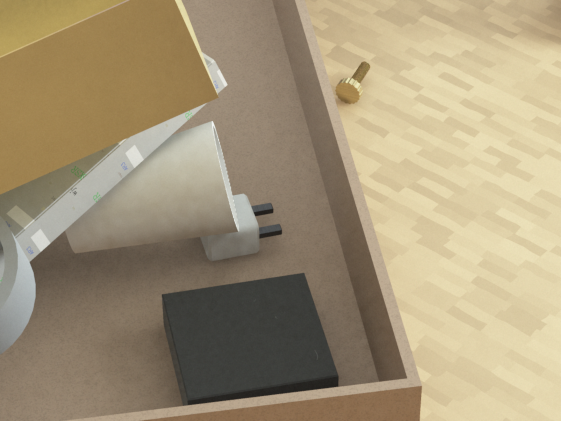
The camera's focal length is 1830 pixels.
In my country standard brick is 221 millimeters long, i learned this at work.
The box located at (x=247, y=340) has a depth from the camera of 1098 millimeters.
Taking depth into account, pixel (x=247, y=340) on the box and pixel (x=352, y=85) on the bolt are 279 millimeters apart.
